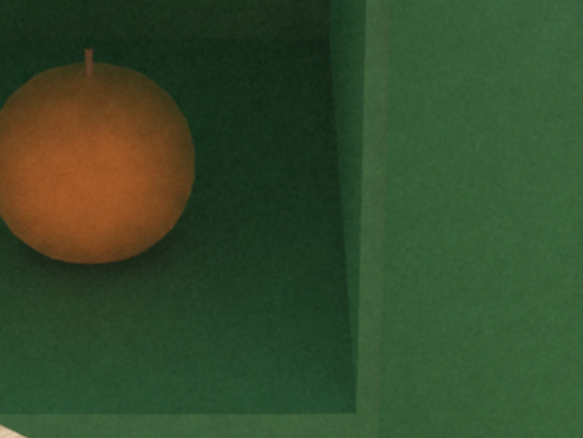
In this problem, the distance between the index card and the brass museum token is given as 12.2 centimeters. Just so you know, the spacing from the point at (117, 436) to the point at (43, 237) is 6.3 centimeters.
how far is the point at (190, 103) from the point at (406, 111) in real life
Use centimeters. I get 18.5 centimeters.
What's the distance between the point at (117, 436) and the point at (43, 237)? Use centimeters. You said it's 6.3 centimeters.
